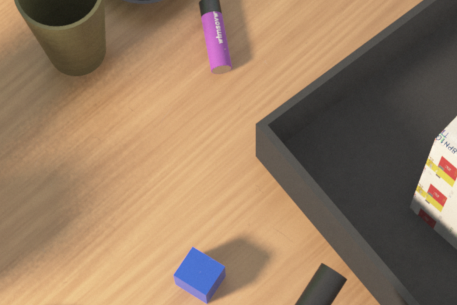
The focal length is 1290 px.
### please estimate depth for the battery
Approx. 109.3 centimetres

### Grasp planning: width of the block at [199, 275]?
Approx. 3.5 centimetres

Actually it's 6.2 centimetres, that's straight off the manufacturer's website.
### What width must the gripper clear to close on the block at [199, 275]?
6.2 centimetres

